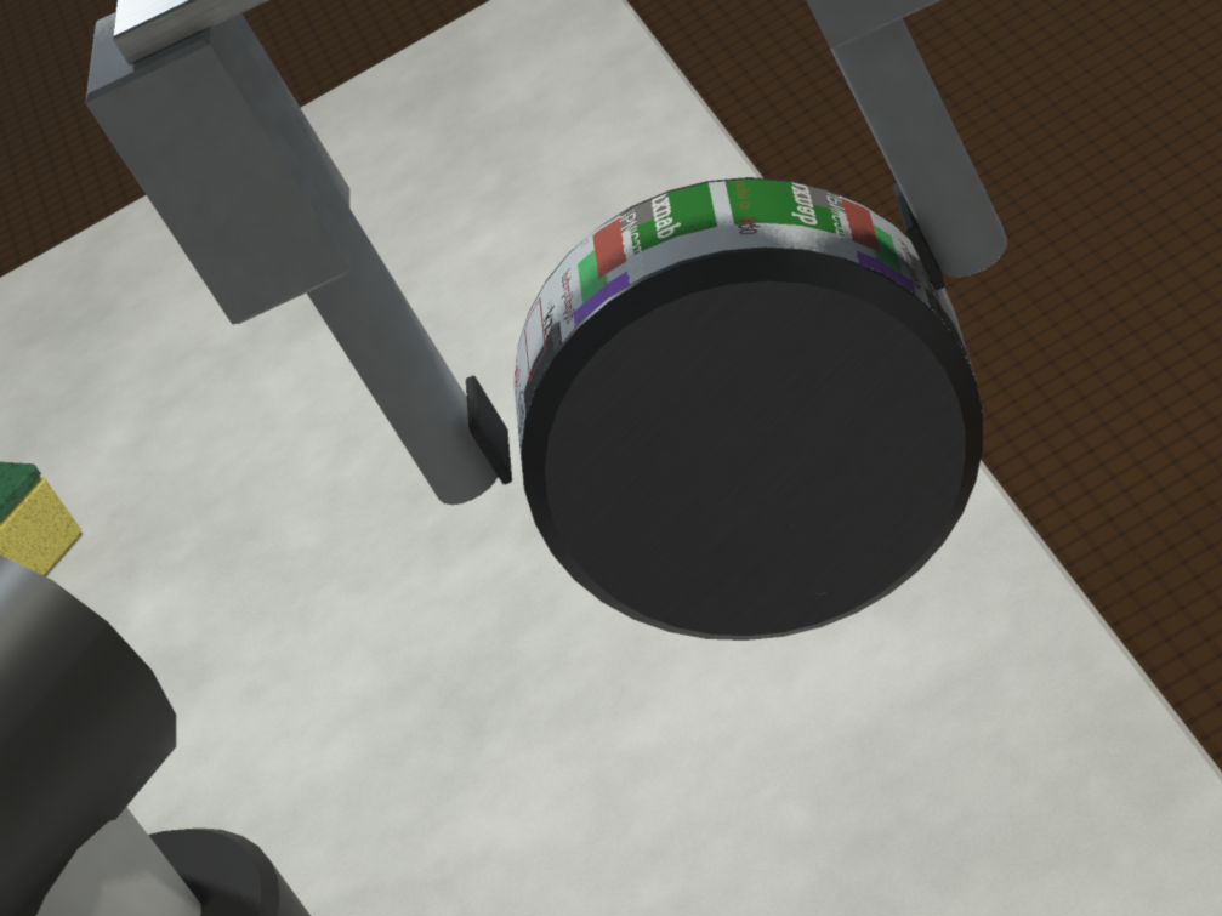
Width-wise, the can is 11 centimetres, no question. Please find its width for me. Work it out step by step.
Physical size: about 11.0 cm (as stated)
So the width is 11.0 cm.
